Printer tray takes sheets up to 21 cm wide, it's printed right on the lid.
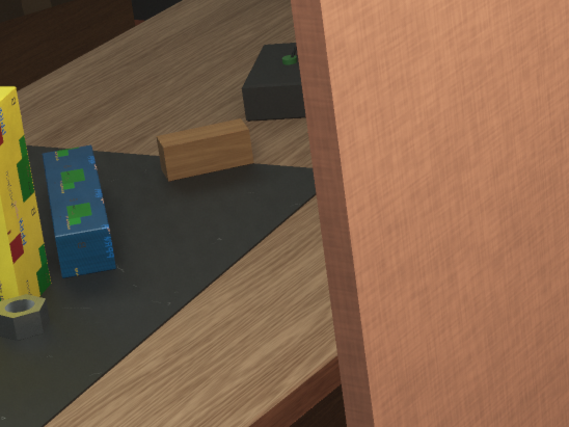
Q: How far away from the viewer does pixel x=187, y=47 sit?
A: 254 cm.
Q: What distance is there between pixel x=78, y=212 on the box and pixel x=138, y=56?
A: 53 cm.
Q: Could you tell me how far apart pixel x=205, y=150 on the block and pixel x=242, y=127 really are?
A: 4 cm.
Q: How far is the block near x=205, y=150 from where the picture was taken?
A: 218 cm.
